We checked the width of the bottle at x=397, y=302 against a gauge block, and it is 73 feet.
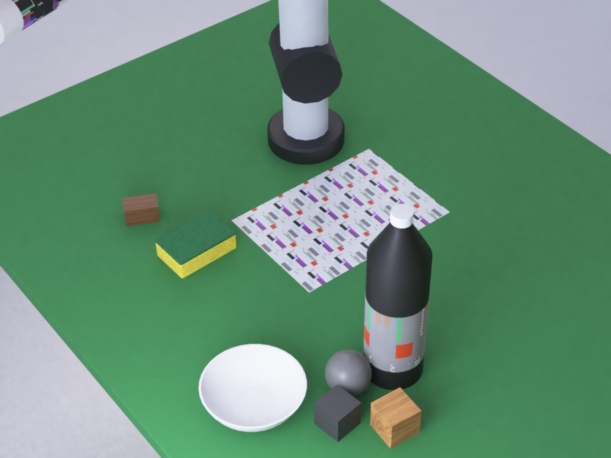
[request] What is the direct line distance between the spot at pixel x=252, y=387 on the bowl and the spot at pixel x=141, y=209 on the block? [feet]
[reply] roughly 1.3 feet
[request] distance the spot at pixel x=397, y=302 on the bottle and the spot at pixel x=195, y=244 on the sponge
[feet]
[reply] roughly 1.4 feet
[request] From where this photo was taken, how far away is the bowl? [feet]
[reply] roughly 5.8 feet
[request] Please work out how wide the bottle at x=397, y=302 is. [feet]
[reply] That 73 feet doesn't fit this picture. I'd estimate 0.3 feet.
